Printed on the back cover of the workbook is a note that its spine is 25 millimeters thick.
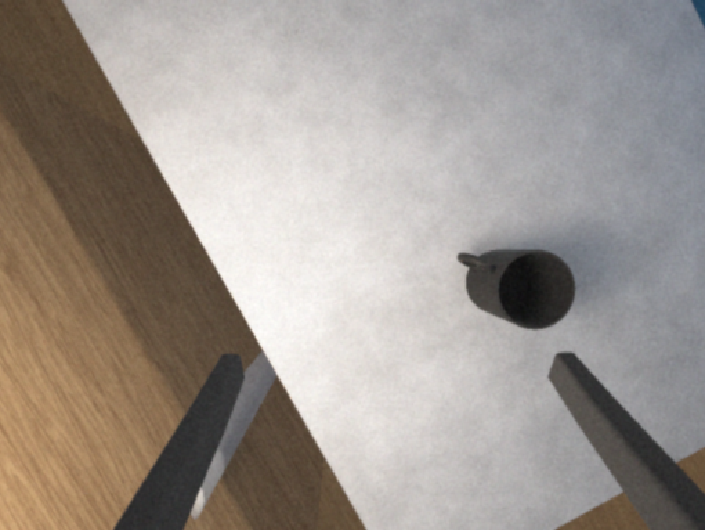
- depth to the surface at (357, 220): 490 millimeters.
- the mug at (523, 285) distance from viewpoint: 494 millimeters.
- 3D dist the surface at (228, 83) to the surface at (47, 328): 379 millimeters.
